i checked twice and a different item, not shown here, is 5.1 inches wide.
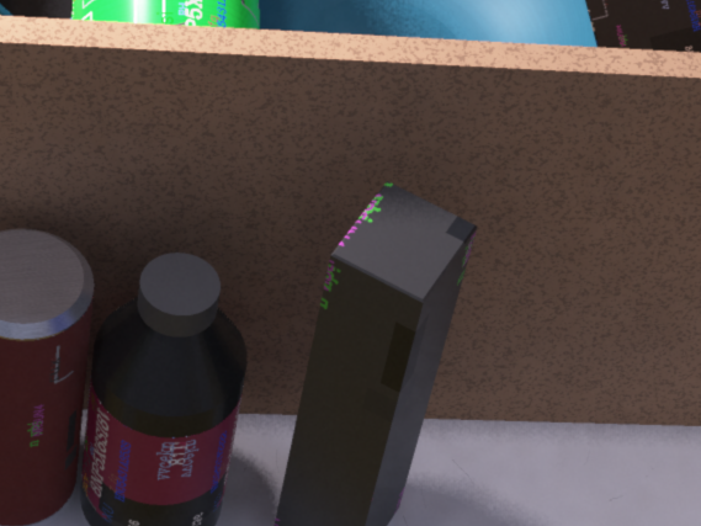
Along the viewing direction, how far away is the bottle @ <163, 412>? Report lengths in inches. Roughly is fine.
35 inches.
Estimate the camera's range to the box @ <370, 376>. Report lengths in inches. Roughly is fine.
35 inches.
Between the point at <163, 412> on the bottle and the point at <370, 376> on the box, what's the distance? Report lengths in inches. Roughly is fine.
approx 3 inches
